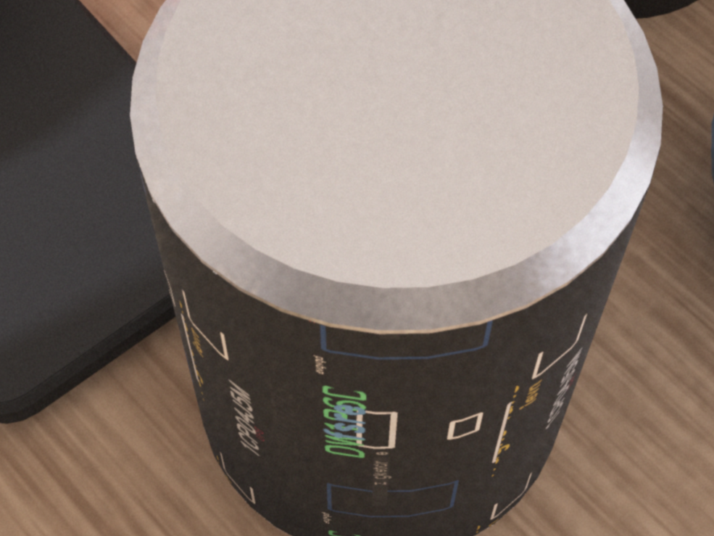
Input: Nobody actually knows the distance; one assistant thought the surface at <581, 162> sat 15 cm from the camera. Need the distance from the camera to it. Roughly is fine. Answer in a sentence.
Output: In camera coordinates, the surface at <581, 162> has a depth of 18 cm.
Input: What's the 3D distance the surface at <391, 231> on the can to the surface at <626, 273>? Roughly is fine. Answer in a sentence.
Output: The surface at <391, 231> on the can and the surface at <626, 273> are 13 cm apart.
